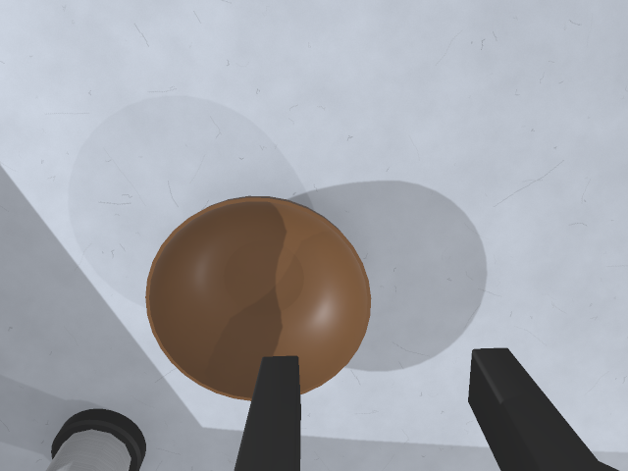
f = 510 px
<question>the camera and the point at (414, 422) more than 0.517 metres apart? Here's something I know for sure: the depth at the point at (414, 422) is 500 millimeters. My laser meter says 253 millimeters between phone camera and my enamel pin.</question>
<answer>No</answer>
